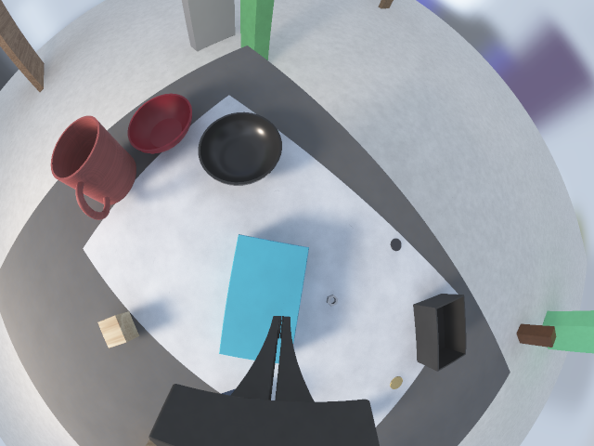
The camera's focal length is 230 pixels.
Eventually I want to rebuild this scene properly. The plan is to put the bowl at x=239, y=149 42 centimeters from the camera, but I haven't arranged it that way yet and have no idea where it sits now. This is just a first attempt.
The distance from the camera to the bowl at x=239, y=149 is 30.3 centimeters.
